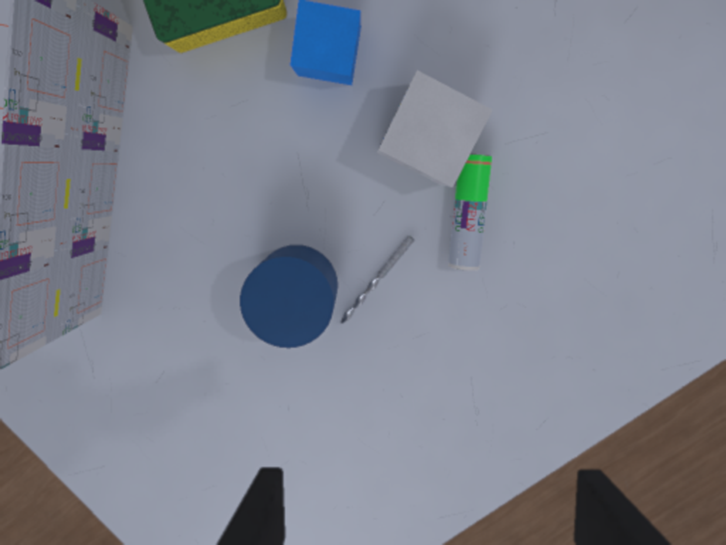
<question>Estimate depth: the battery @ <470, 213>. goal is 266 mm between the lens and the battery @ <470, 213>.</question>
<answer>286 mm.</answer>
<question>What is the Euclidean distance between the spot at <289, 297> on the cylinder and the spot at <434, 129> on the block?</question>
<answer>113 mm.</answer>
